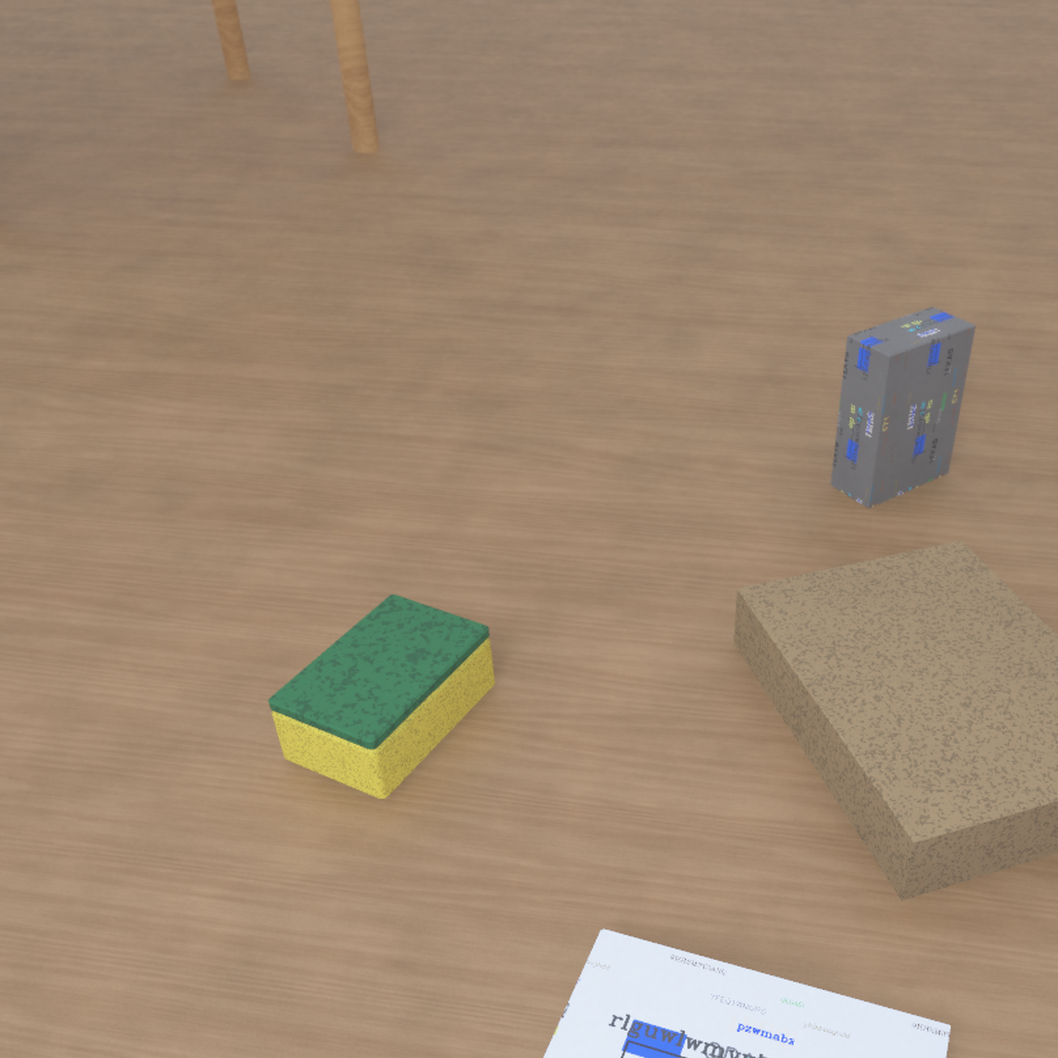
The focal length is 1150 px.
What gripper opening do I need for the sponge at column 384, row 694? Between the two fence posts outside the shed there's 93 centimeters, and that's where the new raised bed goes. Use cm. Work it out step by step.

Distance from the camera ≈ 50.4 cm
Edges: (335, 643), (438, 742)
Size in pixels = √((438 − 335)² + (742 − 643)²) = 143 px
Actual size = distance from the camera × size in pixels ÷ focal length = 50.4 × 143 ÷ 1150 = 6.3 cm
